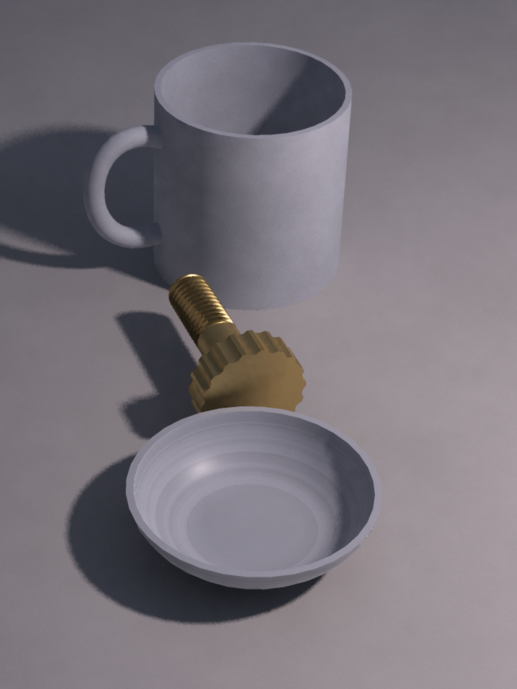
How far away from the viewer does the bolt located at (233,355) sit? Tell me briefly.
In camera coordinates, the bolt located at (233,355) has a depth of 742 mm.
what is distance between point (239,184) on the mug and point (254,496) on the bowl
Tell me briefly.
Going straight from point (239,184) on the mug to point (254,496) on the bowl covers 152 mm.
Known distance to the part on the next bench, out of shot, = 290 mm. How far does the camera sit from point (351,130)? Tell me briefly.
In camera coordinates, point (351,130) has a depth of 985 mm.
